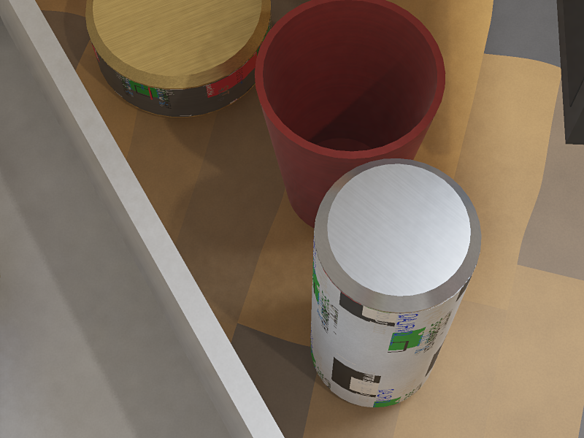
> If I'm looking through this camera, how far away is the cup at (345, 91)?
466 mm
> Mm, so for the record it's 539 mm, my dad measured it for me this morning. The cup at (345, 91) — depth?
539 mm
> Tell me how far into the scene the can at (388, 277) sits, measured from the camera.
384 mm
